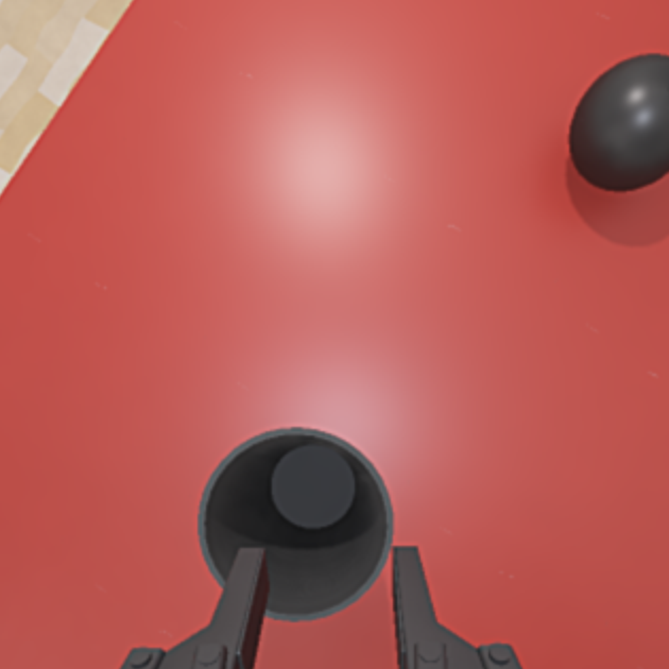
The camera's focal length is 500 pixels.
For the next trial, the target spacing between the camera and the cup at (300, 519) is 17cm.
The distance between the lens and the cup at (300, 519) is 30cm.
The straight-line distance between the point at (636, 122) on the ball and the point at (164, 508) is 34cm.
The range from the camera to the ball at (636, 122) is 27cm.
